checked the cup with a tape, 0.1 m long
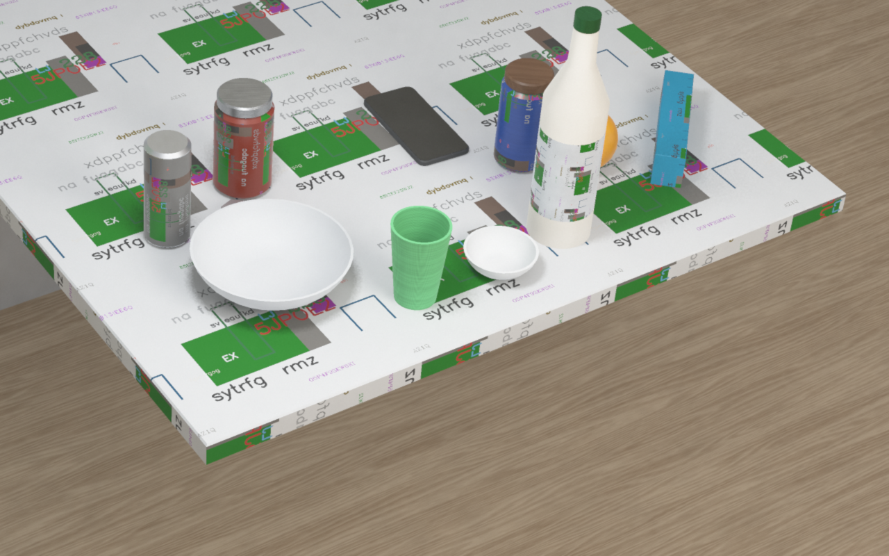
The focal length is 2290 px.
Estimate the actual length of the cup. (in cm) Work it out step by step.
True span ≈ 10.0 cm (given)
So the length is 10.0 cm.
